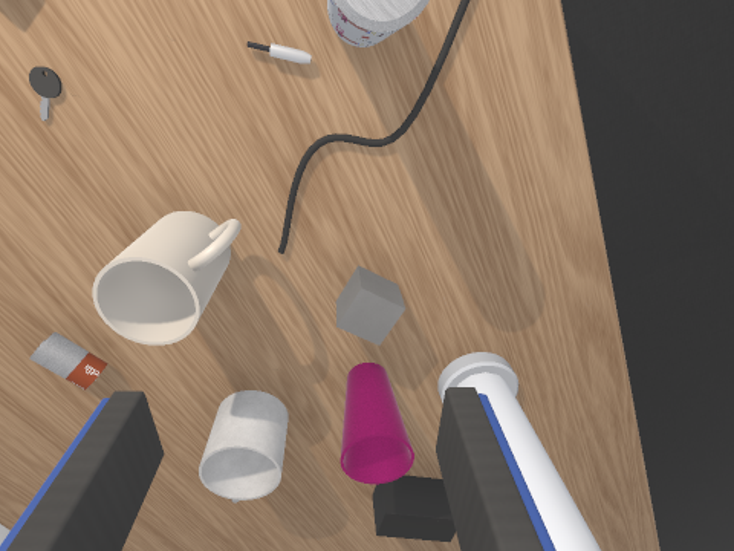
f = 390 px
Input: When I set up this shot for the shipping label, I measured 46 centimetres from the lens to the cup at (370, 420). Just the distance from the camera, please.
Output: 46 centimetres
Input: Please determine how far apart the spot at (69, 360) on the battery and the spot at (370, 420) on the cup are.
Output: 39 centimetres
